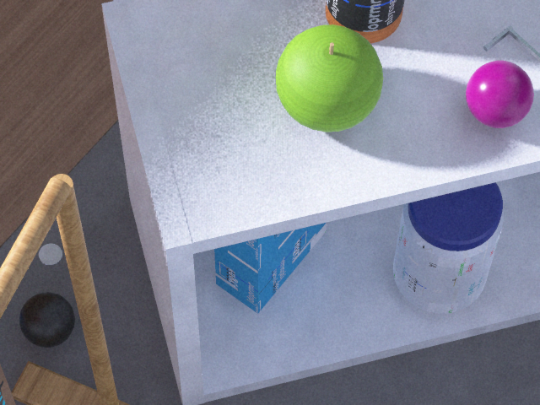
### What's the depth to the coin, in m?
1.4

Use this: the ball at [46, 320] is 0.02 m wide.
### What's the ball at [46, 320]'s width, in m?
0.02

